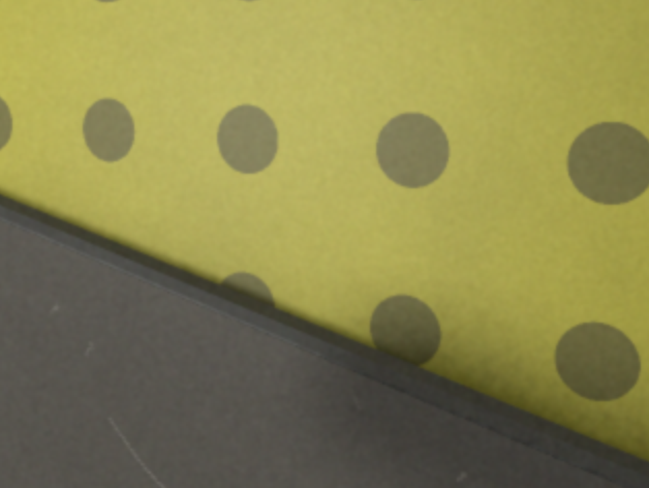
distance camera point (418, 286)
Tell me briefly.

The camera depth at point (418, 286) is 0.141 metres.

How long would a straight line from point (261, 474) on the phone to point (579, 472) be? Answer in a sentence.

The vector from point (261, 474) on the phone to point (579, 472) has a length of 0.051 metres.

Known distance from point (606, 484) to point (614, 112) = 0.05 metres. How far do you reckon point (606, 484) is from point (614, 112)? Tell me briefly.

Between point (606, 484) and point (614, 112), the distance is 0.05 metres.

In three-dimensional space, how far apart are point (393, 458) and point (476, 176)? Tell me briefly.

From point (393, 458) to point (476, 176) it is 0.044 metres.

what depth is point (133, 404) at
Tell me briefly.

The camera is separated from point (133, 404) by 0.154 metres.

